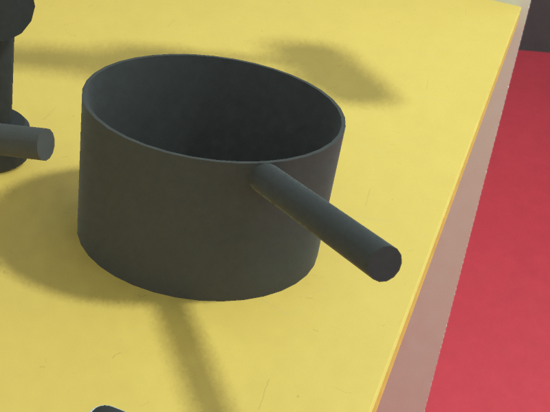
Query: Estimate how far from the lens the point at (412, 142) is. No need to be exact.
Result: 44 inches.
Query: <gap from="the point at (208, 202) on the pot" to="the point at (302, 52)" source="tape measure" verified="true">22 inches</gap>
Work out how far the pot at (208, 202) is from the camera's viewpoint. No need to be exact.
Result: 30 inches.
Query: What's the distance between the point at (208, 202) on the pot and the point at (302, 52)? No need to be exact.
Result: 22 inches.
